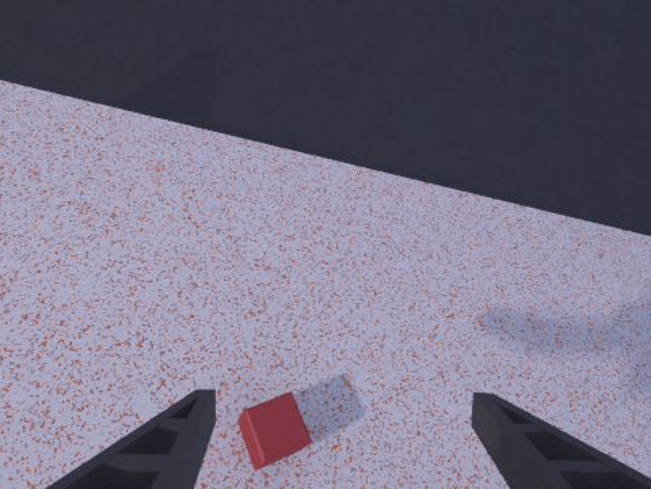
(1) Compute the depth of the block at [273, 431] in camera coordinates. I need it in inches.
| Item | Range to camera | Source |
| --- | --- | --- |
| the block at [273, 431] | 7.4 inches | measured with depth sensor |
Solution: 7.4 inches.
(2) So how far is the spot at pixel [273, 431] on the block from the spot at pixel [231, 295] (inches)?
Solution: 3.1 inches.
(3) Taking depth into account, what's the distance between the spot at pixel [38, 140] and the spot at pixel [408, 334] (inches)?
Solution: 9.4 inches.
